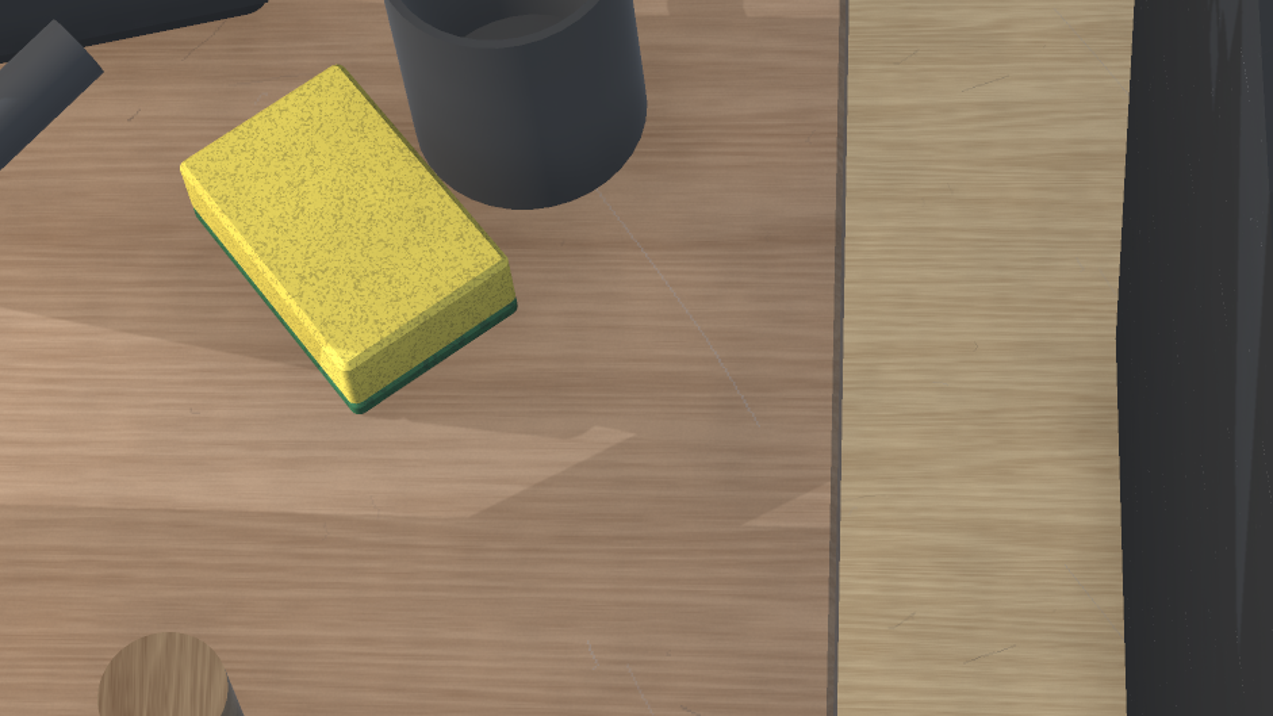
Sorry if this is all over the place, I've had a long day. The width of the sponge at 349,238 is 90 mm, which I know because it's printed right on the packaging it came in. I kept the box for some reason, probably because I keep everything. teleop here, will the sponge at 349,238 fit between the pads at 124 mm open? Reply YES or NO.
YES.
